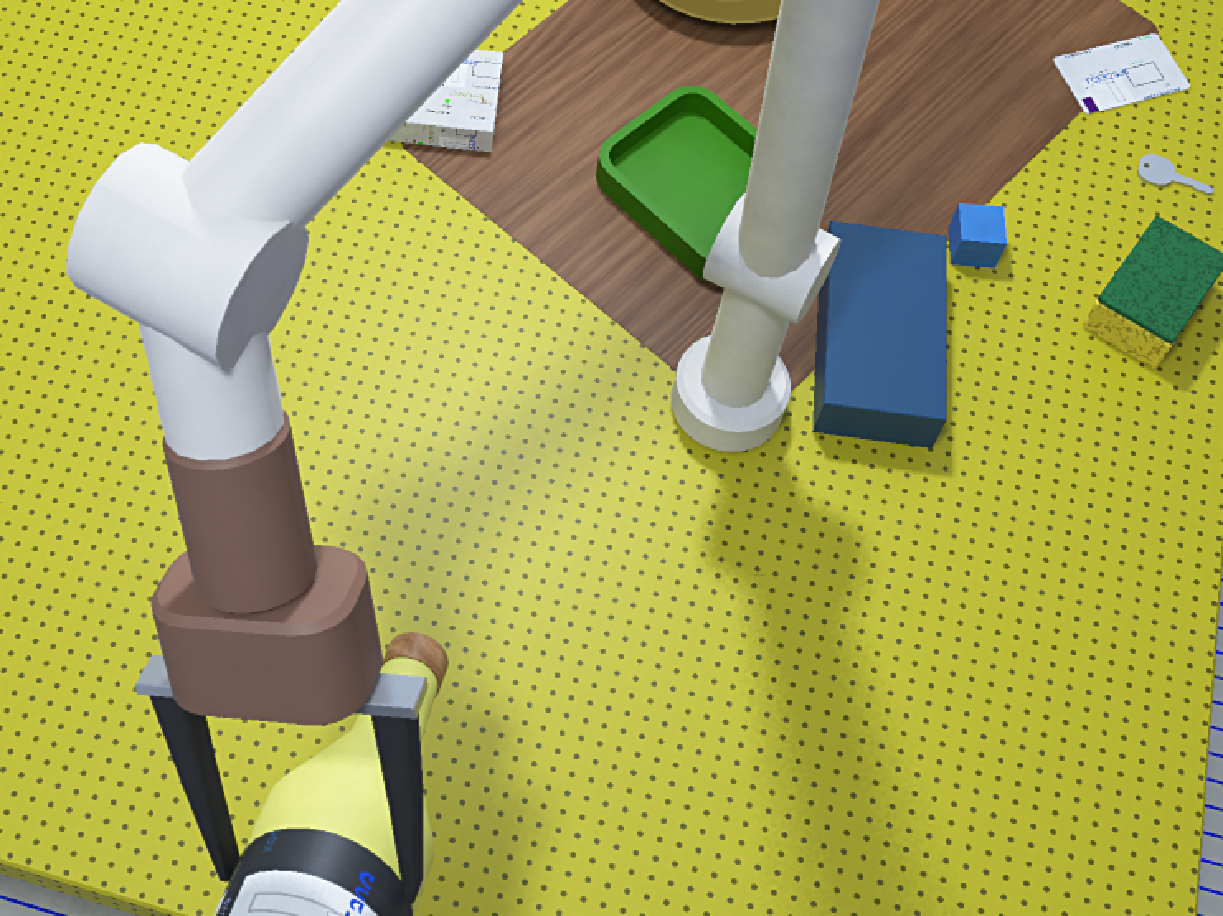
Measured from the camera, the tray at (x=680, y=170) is 1.43 m away.
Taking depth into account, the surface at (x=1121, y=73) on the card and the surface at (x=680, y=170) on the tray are 0.35 m apart.
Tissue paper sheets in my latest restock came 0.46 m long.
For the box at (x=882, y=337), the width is 0.08 m.
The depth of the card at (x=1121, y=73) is 1.48 m.
